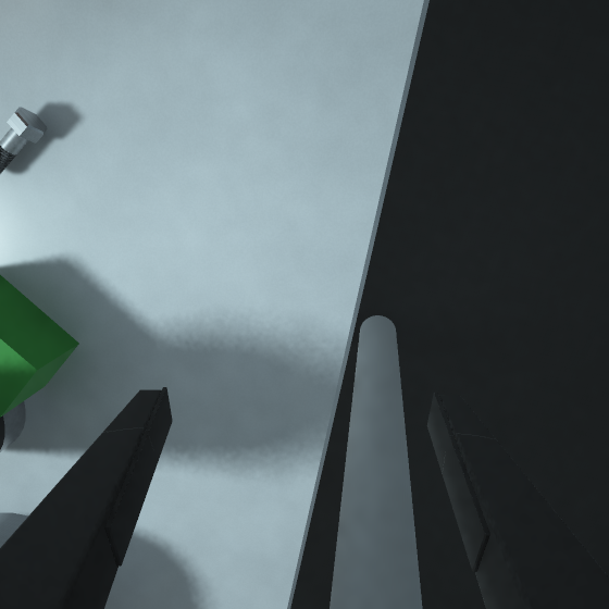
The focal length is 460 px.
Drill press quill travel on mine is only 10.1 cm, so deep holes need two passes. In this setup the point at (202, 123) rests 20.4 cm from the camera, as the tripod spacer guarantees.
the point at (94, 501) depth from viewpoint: 8.9 cm
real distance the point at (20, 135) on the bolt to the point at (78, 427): 15.9 cm
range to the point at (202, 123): 20.4 cm
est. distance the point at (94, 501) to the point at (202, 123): 16.5 cm
